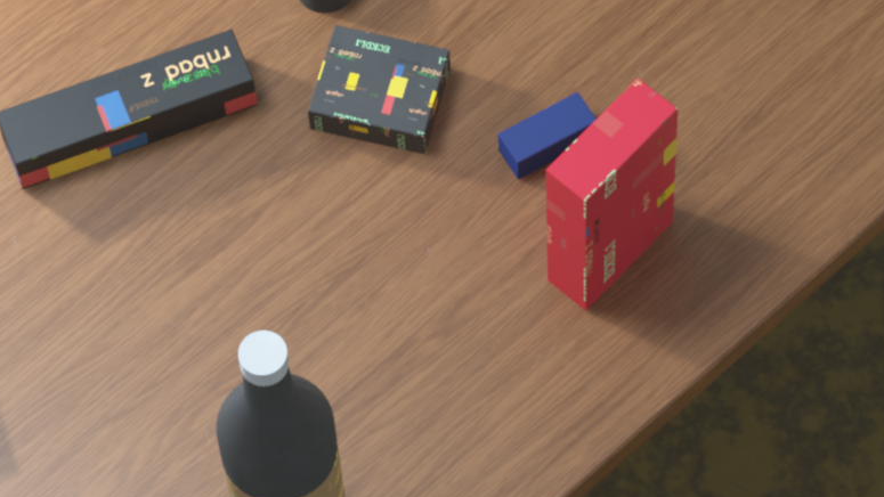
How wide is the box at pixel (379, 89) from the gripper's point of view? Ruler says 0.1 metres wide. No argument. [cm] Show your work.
Physical span ≈ 10.0 cm (your figure)
Answer: 10.0 cm
